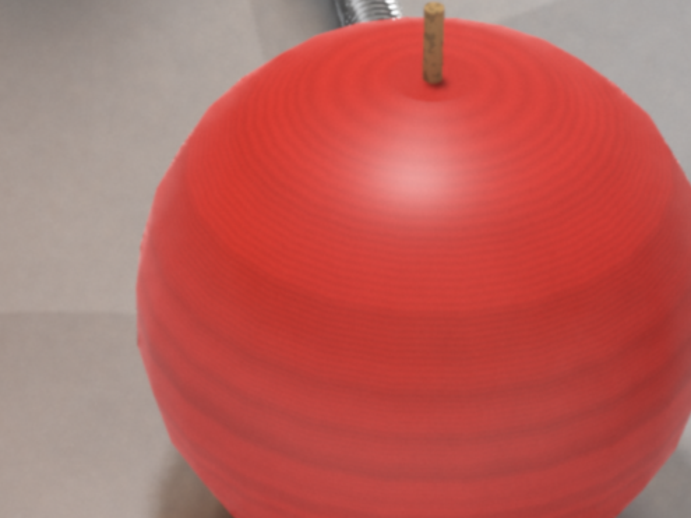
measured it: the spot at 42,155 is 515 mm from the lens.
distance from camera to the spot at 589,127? The range from the camera to the spot at 589,127 is 409 mm.
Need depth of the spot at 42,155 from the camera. The z-distance from the camera to the spot at 42,155 is 515 mm.
